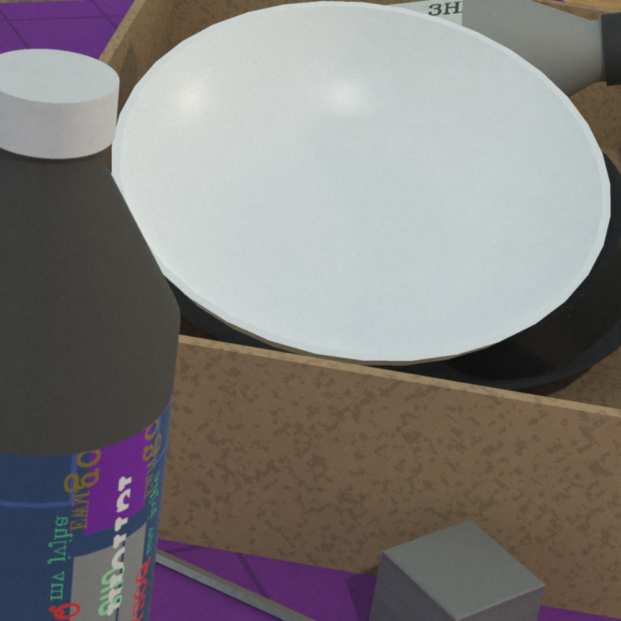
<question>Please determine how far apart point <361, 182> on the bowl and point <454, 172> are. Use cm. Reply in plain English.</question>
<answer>Roughly 3.7 centimetres in a straight line.</answer>
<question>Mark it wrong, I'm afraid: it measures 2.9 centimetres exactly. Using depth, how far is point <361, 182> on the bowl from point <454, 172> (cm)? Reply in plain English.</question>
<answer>I get 2.9 centimetres.</answer>
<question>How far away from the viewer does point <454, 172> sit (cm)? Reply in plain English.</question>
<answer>The camera is 50.8 centimetres from point <454, 172>.</answer>
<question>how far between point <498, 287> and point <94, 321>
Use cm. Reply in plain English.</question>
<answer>20.6 centimetres</answer>
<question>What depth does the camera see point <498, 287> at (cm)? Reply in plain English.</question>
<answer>The camera is 47.5 centimetres from point <498, 287>.</answer>
